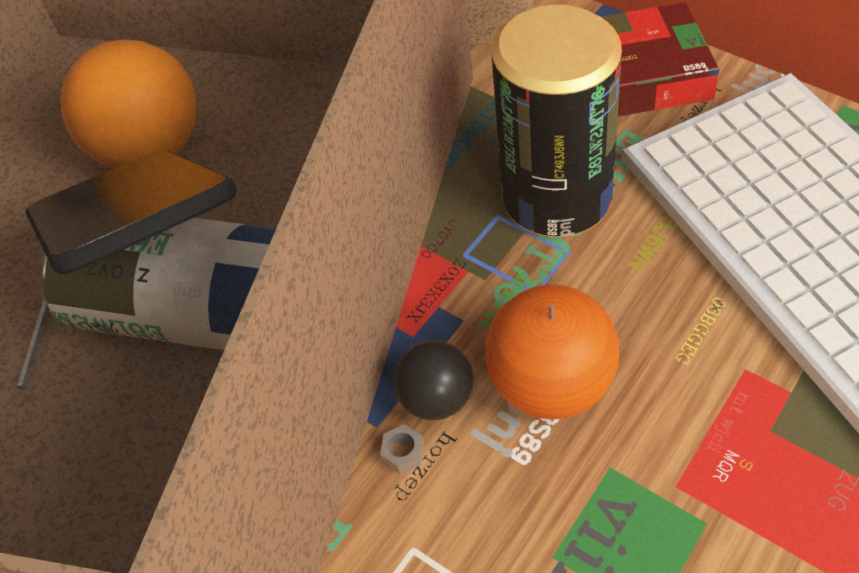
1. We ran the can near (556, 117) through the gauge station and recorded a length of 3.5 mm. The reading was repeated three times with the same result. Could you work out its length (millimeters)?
I think there's been a mix-up: it looks like 131 mm, not 3.5 mm.
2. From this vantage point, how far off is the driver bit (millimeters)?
522 mm.
